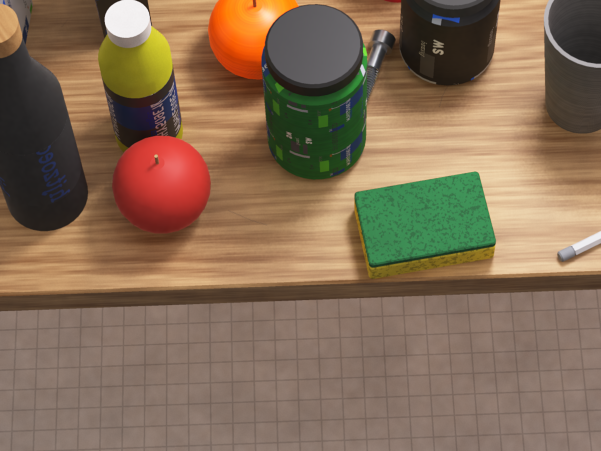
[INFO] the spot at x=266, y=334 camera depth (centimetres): 202
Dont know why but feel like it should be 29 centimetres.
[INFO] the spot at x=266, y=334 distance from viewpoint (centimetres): 202
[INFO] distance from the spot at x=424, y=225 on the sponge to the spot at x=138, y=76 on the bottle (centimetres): 23
